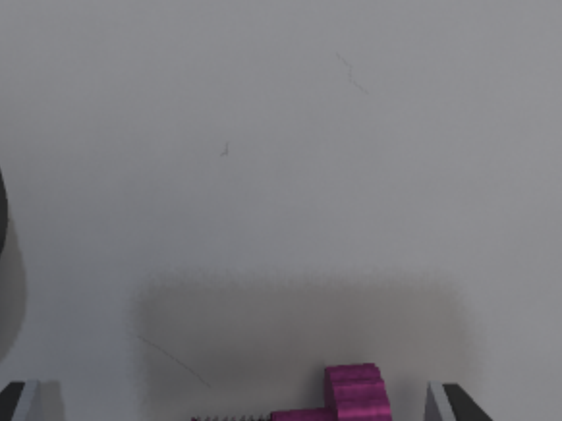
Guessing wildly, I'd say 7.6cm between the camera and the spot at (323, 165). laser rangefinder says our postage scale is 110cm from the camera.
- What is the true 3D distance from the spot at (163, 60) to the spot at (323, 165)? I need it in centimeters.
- 3.3cm
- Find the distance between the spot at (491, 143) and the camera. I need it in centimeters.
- 13.2cm
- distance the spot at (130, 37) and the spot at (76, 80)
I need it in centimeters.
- 1.1cm
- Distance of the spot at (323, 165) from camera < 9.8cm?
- No
